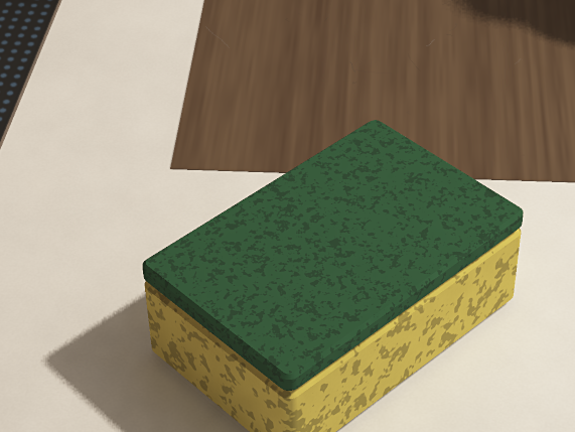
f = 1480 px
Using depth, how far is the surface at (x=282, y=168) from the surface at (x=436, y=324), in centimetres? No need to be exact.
A straight line from the surface at (x=282, y=168) to the surface at (x=436, y=324) would be 9 cm long.

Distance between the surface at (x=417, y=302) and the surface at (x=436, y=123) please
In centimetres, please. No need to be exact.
The segment joining the surface at (x=417, y=302) and the surface at (x=436, y=123) has a length of 11 cm.

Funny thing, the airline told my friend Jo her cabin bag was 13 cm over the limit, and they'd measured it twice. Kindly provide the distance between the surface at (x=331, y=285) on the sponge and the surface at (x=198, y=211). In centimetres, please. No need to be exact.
The Euclidean distance from the surface at (x=331, y=285) on the sponge to the surface at (x=198, y=211) measures 9 cm.

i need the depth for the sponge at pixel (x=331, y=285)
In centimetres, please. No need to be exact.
The range from the camera to the sponge at pixel (x=331, y=285) is 38 cm.

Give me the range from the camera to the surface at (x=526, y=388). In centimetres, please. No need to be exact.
Relative to the camera, the surface at (x=526, y=388) sits at a depth of 40 cm.

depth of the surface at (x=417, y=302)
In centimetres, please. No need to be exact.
The camera sees the surface at (x=417, y=302) at a depth of 38 cm.

